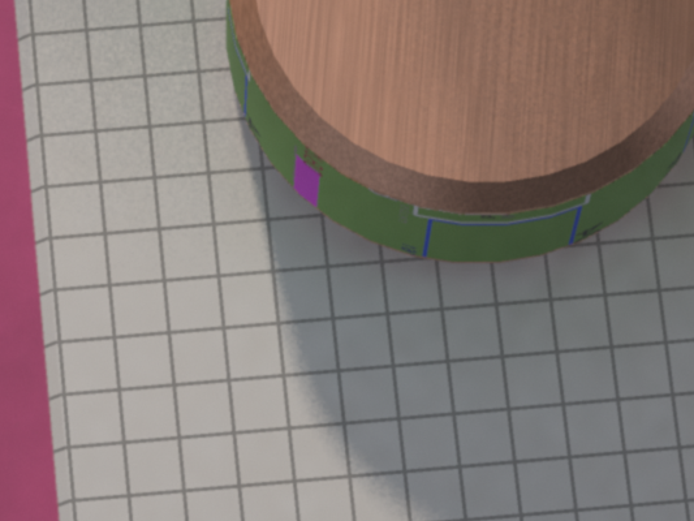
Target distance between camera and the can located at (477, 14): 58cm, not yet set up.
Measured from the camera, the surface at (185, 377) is 80.8cm away.
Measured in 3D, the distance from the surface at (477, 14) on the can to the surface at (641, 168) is 3.7cm.
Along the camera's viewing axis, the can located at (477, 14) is 79.3cm out.
